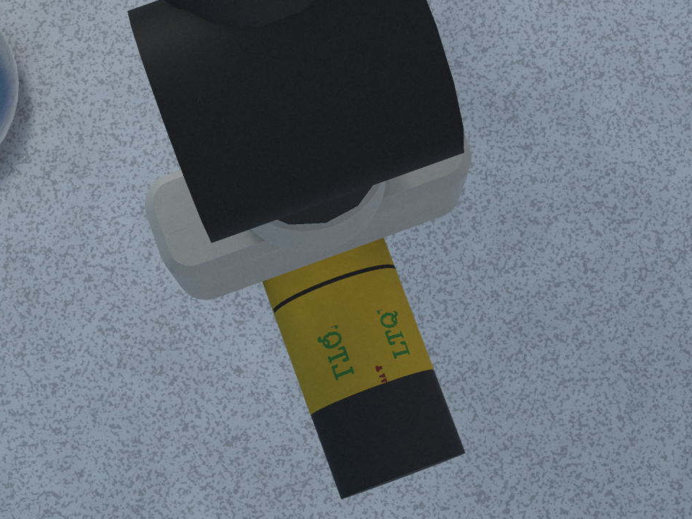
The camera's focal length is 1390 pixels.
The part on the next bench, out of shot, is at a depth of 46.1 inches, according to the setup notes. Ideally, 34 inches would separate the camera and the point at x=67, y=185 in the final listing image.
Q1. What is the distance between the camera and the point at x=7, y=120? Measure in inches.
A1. approx. 39.2 inches

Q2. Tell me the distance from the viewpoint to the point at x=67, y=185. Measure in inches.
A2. approx. 39.7 inches

